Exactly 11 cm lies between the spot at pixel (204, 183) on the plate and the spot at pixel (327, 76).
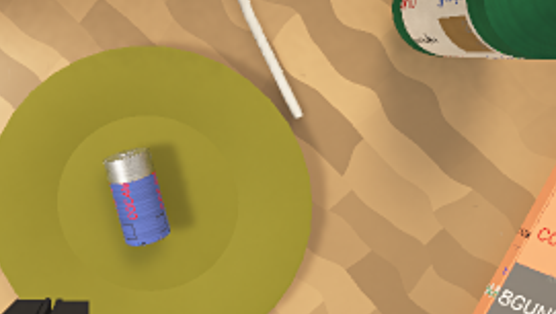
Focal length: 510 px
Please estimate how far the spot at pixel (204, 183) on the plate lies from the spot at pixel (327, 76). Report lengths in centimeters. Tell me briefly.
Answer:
According to the information above, 11 cm.
